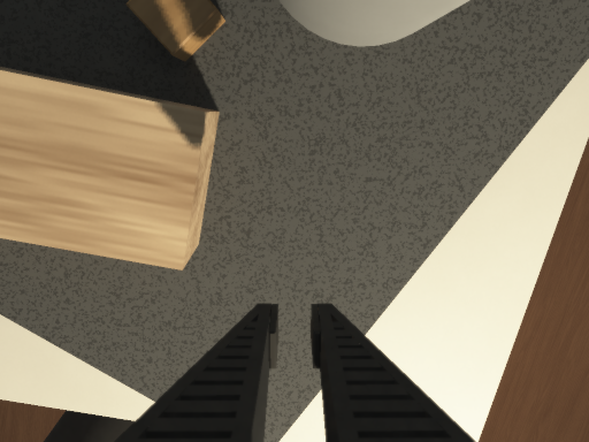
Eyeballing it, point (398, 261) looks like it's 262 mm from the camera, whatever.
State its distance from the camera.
Around 200 mm.
